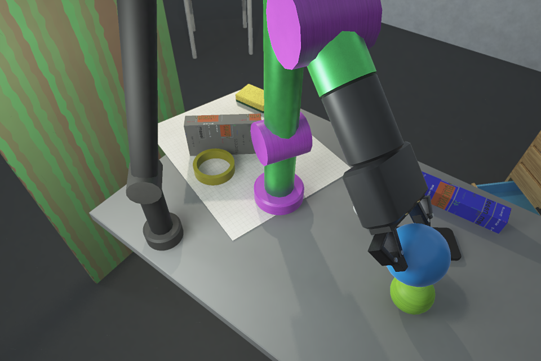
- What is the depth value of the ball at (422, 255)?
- 372 millimetres
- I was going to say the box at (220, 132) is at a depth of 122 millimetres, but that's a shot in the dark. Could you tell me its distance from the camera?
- 849 millimetres
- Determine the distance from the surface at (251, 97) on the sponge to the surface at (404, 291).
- 625 millimetres
